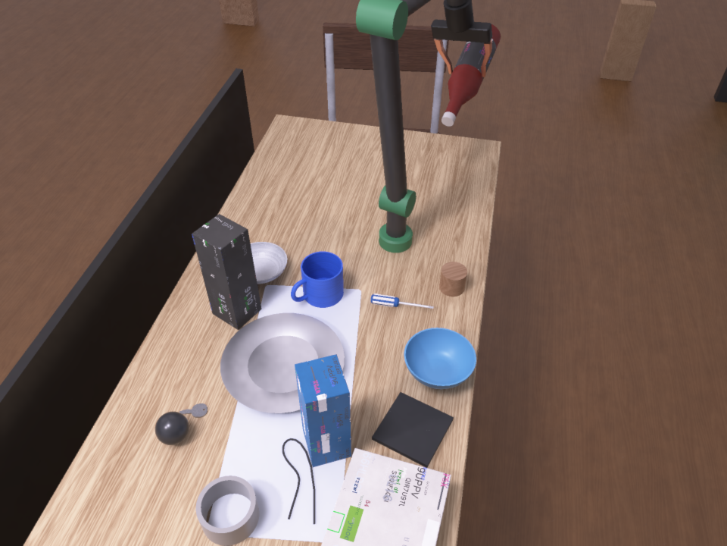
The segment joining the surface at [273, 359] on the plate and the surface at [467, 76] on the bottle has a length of 2.6 feet.
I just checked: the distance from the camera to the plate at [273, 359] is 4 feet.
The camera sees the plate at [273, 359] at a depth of 4 feet.
